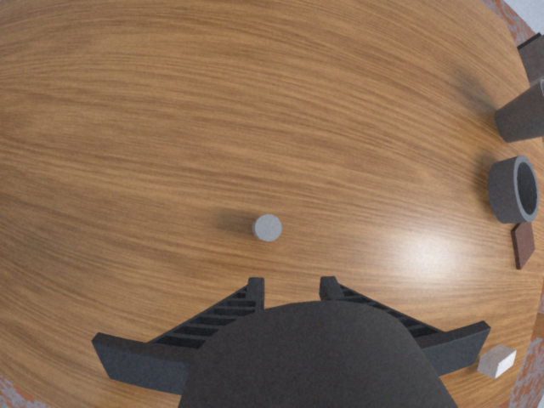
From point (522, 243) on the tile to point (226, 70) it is 49.2 centimetres.
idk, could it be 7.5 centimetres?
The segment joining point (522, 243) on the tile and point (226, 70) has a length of 49.2 centimetres.
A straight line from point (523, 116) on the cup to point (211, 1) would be 46.2 centimetres long.
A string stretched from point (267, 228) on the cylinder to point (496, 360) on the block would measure 39 centimetres.
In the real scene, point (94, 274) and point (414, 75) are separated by 43.3 centimetres, point to point.
